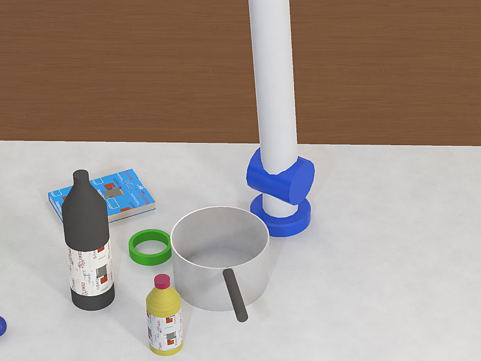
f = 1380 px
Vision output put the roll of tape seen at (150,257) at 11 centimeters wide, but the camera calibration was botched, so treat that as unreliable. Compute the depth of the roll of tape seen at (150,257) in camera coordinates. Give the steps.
Real size ≈ 8.8 cm
Opposite edges: (128, 249), (170, 245)
Apparent size = √((170 − 128)² + (249 − 245)²) = 42 px
Distance from the camera = focal length × real size / apparent size = 1380 × 8.8 / 42 = 289.1 cm
